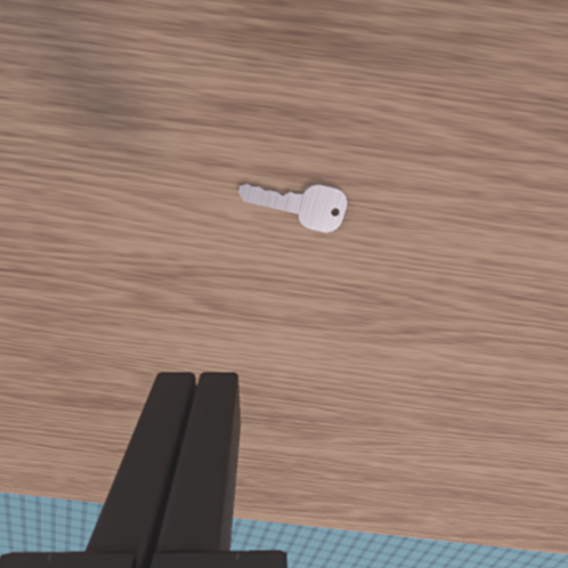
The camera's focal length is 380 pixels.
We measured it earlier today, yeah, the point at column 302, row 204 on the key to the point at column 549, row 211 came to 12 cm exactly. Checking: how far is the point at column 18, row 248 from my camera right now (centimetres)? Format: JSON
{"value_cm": 20.1}
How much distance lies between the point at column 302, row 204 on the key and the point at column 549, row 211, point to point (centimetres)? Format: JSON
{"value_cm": 12}
